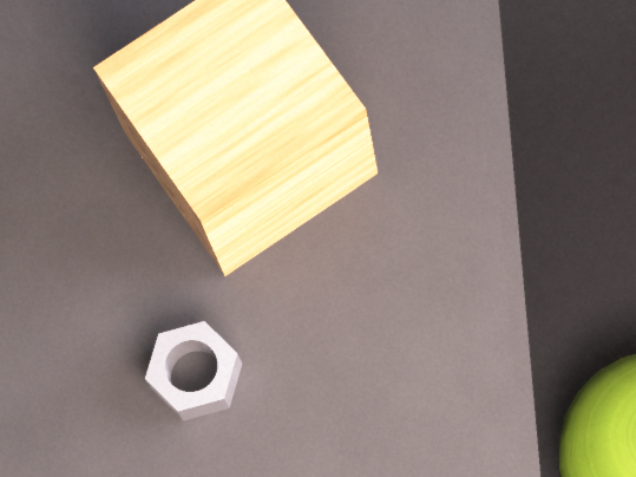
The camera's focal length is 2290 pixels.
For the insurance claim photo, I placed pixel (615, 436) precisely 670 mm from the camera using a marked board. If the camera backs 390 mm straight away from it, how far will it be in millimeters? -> That comes to 1060 mm.
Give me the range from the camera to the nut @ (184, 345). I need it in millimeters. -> That's 453 mm.
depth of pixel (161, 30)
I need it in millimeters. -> 440 mm from the camera.
